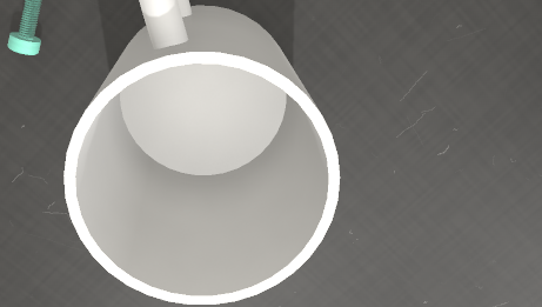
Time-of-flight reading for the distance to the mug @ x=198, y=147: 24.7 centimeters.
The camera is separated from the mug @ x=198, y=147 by 24.7 centimeters.
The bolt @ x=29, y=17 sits 21.7 centimeters from the camera.
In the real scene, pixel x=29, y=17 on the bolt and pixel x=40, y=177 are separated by 6.9 centimeters, point to point.
